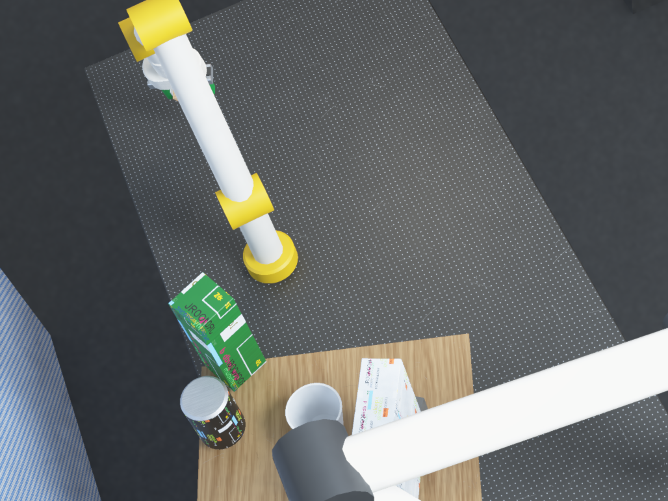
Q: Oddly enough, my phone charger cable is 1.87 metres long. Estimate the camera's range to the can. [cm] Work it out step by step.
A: Real size ≈ 7.2 cm
Endpoints: (192, 426), (233, 399)
Size in the image = √((233 - 192)² + (426 - 399)²) = 49 px
Focal length ≈ 1550 px
Distance = focal length × real size / size in the image = 1550 × 7.2 / 49 = 227.8 cm
